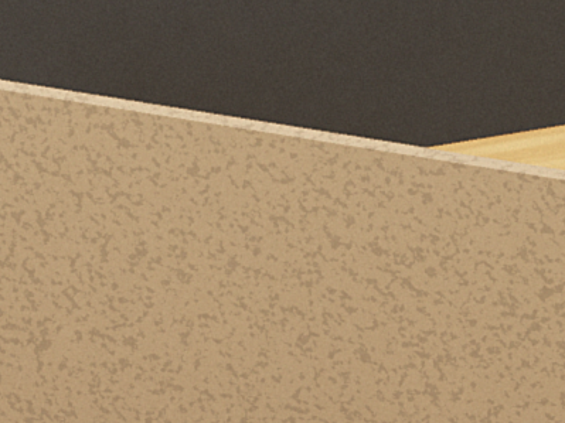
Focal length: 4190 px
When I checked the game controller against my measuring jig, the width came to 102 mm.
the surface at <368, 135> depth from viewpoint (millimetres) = 1563
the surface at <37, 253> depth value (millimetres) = 1067
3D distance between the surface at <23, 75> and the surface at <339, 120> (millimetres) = 123
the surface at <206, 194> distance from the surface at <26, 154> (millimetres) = 49
